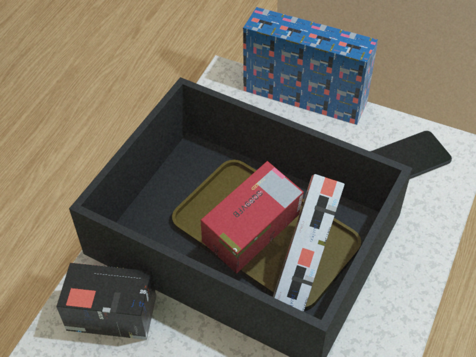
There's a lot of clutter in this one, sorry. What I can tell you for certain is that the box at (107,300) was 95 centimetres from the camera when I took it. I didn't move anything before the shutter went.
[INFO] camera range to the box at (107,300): 95 centimetres
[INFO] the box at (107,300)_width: 12.3 centimetres
